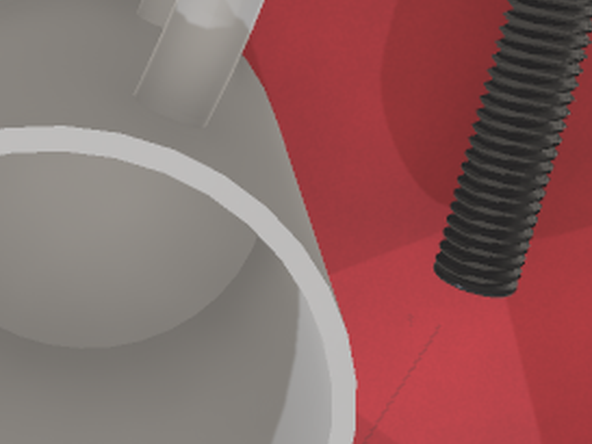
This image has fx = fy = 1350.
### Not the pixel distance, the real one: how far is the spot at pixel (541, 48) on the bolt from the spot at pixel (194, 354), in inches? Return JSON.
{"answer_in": 3.2}

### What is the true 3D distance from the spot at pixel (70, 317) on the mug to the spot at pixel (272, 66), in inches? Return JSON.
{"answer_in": 2.4}

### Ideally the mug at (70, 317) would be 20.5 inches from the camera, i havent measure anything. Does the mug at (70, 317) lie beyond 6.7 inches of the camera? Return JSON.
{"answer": true}

